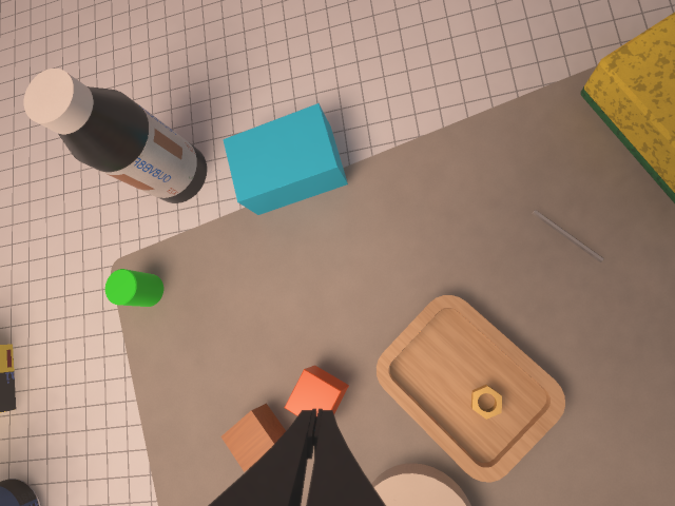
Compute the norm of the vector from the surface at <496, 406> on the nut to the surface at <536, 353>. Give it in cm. about 4.1cm
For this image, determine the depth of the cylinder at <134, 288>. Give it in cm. about 28.7cm
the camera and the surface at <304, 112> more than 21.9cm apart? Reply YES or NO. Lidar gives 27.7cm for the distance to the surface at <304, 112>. YES
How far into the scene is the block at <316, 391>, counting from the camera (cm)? about 25.5cm
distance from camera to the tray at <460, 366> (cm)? about 26.2cm
